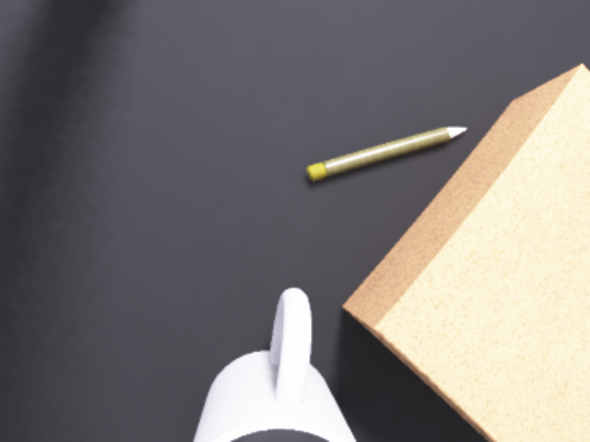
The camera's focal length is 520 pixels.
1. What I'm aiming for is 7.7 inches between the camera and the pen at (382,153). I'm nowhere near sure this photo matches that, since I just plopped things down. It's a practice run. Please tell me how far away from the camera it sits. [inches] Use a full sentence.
The camera is separated from the pen at (382,153) by 10 inches.
